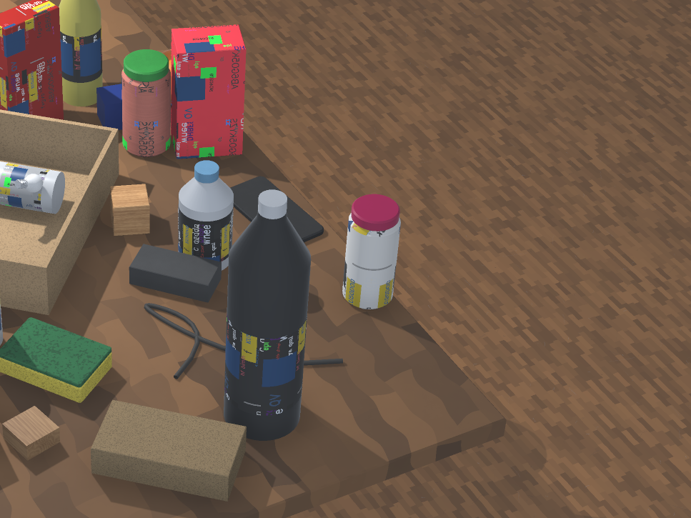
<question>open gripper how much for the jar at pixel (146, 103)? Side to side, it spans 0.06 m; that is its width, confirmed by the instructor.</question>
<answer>0.06 m</answer>
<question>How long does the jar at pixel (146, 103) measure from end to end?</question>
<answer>0.14 m</answer>
